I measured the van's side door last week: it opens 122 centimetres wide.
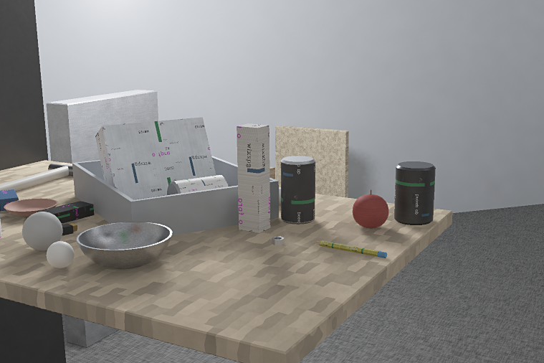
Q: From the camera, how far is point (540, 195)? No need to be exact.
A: 477 centimetres.
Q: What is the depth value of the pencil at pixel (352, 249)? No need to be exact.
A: 118 centimetres.
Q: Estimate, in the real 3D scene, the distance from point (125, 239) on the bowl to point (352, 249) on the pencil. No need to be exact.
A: 39 centimetres.
